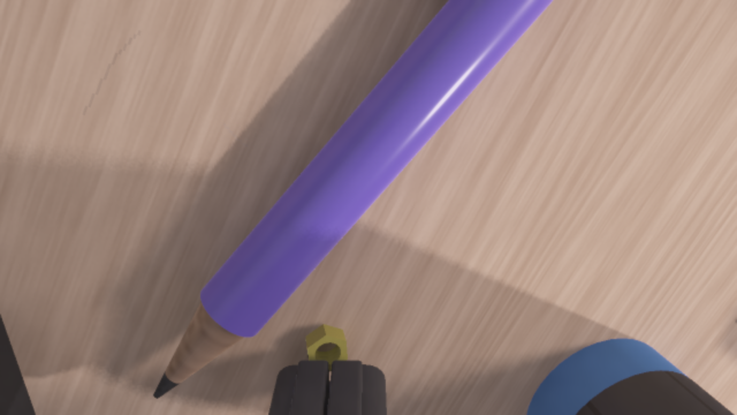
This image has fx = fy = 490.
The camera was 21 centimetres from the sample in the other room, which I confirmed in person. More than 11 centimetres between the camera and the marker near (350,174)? no
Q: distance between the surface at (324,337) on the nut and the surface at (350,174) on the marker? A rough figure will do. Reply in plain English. They're about 5 centimetres apart.
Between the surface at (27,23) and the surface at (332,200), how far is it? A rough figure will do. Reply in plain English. Around 6 centimetres, point to point.
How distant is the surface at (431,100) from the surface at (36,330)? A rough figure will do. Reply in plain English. Just about 10 centimetres.
